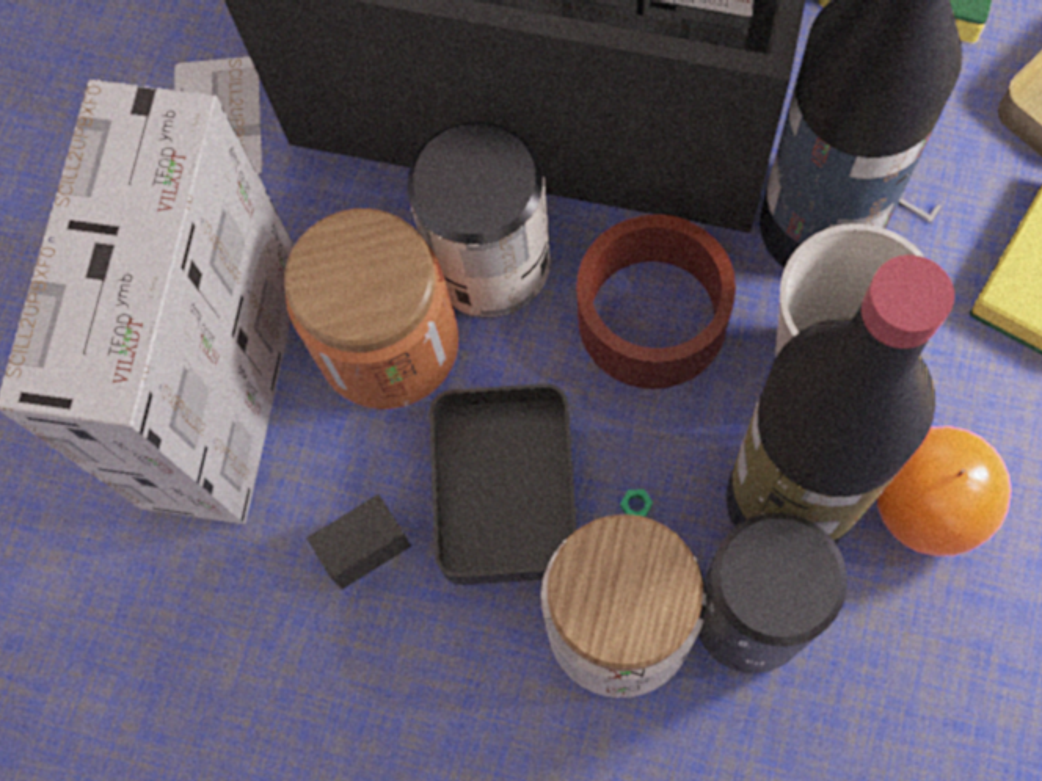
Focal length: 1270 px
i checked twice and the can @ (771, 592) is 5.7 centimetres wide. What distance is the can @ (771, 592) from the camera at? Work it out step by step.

Physical size: about 5.7 cm (as stated)
Edge pixels: (720, 546), (814, 639)
Size in the image = sqrt((814 - 720)^2 + (639 - 546)^2) = 132 px
Depth = focal length * physical size / size in the image = 1270 * 5.7 / 132 = 54.8 cm
